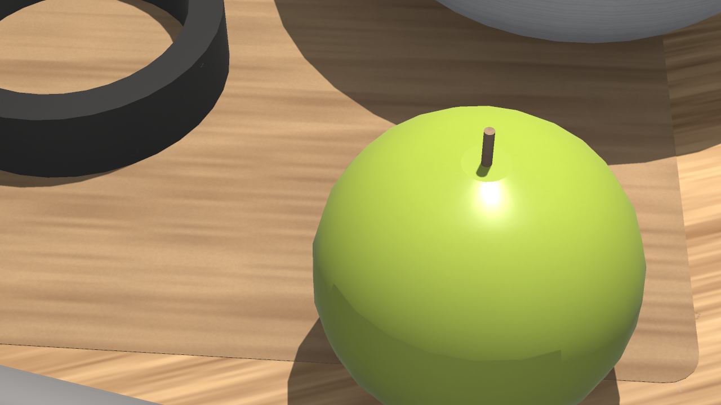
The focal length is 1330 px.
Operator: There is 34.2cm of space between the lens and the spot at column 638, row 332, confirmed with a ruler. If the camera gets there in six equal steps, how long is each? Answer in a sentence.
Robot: It works out to 5.7cm.
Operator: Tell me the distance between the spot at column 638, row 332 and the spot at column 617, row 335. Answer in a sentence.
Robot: It comes to 5.5cm.
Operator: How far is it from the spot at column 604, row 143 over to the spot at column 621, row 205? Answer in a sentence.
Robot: I get 9.8cm.
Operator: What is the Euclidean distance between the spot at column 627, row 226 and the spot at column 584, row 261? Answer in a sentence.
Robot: I get 1.8cm.
